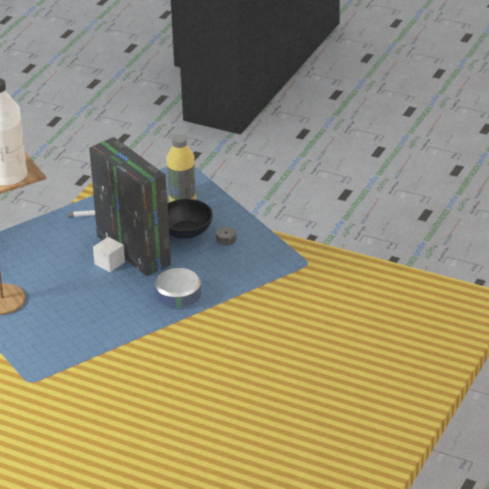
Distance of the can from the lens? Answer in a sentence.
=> Along the camera's viewing axis, the can is 3.34m out.
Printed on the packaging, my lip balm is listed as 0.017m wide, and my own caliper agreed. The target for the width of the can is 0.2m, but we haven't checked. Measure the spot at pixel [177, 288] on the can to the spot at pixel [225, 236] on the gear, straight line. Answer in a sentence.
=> The segment joining the spot at pixel [177, 288] on the can and the spot at pixel [225, 236] on the gear has a length of 0.2m.
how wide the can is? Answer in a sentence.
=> For the can, the width is 0.08m.
